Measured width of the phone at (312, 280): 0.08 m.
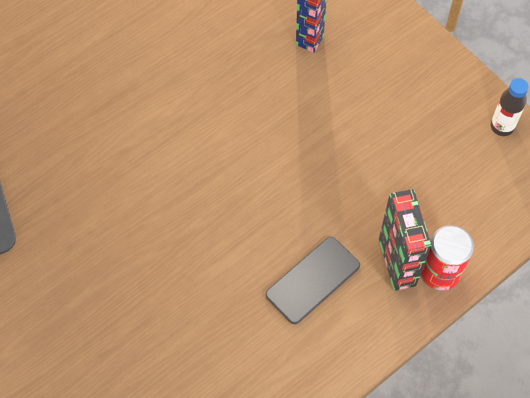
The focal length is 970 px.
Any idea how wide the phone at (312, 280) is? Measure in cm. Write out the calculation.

True size = 8.0 cm, as given
There's nothing to calculate: the width is 8.0 cm.
